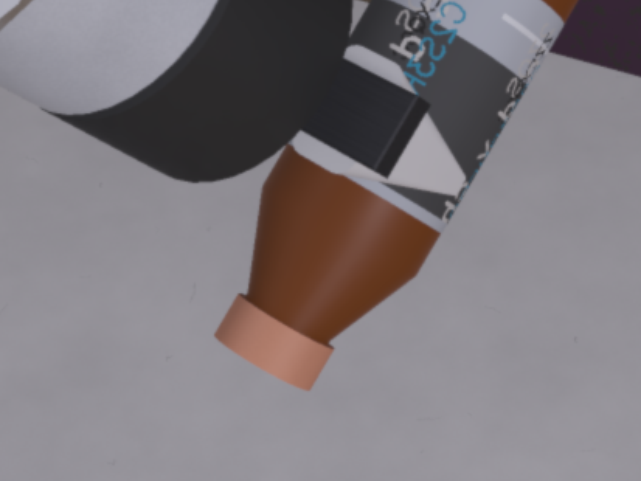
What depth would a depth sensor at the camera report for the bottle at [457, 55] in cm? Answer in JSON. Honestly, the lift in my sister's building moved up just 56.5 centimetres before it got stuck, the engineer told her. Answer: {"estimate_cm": 43.6}
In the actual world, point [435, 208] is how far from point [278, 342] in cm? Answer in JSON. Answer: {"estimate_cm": 5.4}
